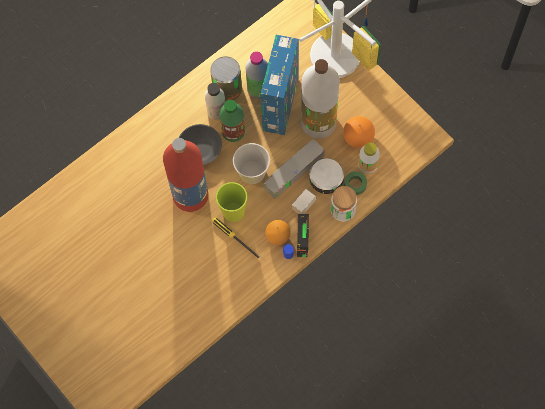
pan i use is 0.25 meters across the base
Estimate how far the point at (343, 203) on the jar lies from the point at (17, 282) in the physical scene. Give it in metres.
Around 0.8 meters.
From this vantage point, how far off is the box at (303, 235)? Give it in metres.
Around 2.79 meters.
